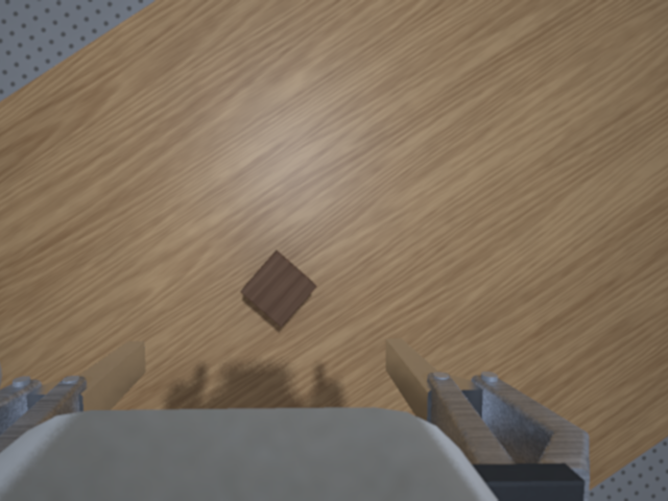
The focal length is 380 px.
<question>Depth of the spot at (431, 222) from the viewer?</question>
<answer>0.454 metres.</answer>
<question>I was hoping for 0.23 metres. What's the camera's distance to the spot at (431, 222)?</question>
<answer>0.454 metres.</answer>
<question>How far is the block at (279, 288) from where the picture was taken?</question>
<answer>0.375 metres.</answer>
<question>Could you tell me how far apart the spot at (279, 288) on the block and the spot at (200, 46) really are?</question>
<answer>0.286 metres.</answer>
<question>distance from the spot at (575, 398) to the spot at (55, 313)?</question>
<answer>0.614 metres.</answer>
